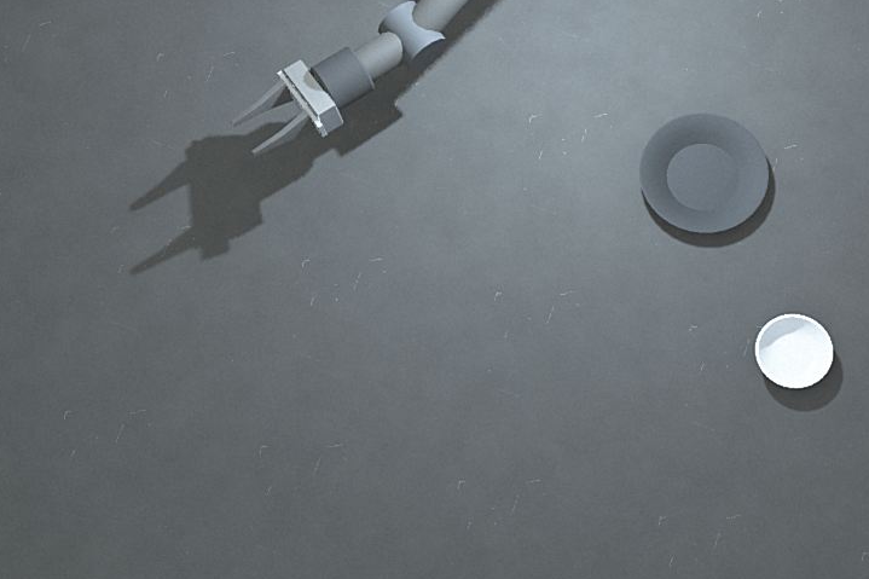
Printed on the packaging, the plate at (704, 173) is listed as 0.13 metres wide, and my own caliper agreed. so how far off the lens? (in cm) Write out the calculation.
Actual size = 13.0 cm (given)
Edges: (639, 173), (768, 173)
Apparent size = 768 - 639 = 129 px
Focal length ≈ 2350 px
Depth = focal length × actual size / apparent size = 2350 × 13.0 / 129 = 236.8 cm
